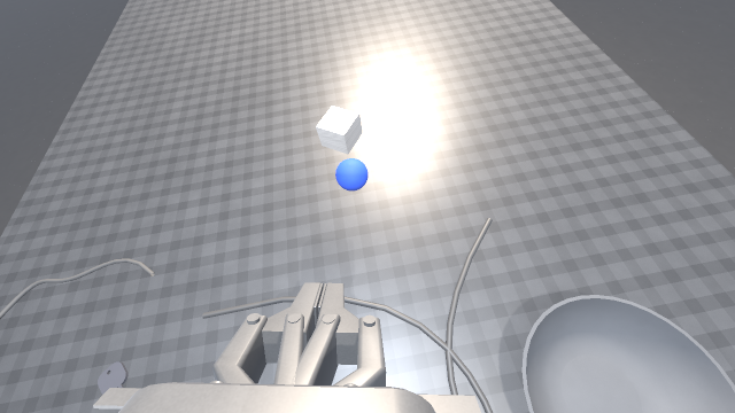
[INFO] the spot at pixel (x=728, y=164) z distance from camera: 140 cm.
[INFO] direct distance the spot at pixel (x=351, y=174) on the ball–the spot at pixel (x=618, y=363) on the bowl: 32.2 cm.
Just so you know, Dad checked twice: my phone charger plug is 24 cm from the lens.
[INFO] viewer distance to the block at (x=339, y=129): 39.6 cm.
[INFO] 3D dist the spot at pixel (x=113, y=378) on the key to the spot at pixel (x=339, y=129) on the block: 37.4 cm.
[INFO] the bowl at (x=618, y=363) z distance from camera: 26.3 cm.
